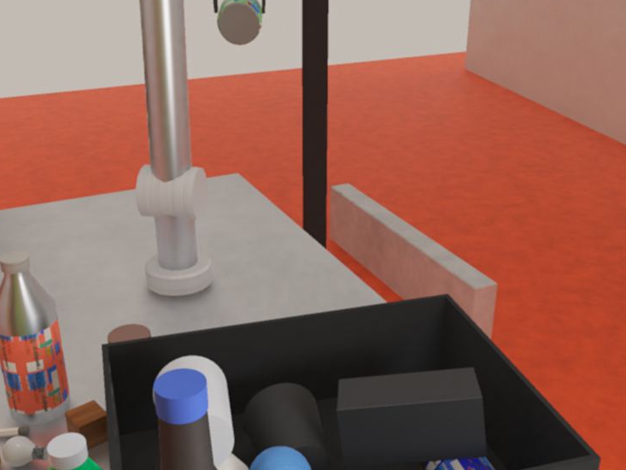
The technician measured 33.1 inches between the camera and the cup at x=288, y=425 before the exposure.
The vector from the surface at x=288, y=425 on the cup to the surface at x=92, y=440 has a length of 10.3 inches.
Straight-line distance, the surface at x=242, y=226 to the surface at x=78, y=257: 12.9 inches.
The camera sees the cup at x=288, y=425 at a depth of 33.1 inches.
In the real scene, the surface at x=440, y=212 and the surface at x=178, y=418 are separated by 119.7 inches, point to point.
